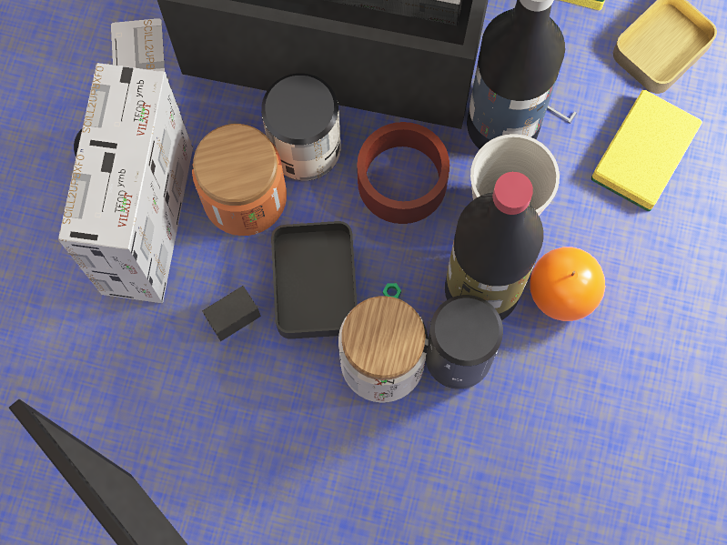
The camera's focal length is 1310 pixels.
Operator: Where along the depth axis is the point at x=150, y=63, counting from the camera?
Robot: Approx. 138.2 centimetres
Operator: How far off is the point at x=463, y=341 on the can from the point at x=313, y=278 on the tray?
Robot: Approx. 20.6 centimetres
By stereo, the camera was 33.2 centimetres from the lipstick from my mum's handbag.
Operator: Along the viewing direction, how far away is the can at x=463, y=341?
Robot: Approx. 117.6 centimetres
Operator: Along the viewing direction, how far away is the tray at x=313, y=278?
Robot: Approx. 131.6 centimetres
